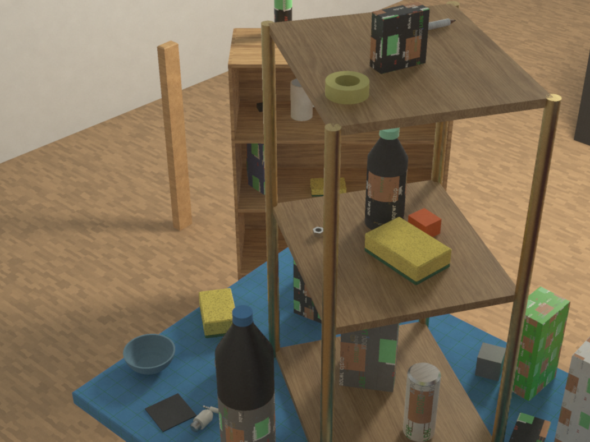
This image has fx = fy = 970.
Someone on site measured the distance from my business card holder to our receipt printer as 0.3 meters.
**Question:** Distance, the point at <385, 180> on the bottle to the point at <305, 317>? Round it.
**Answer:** 0.5 meters.

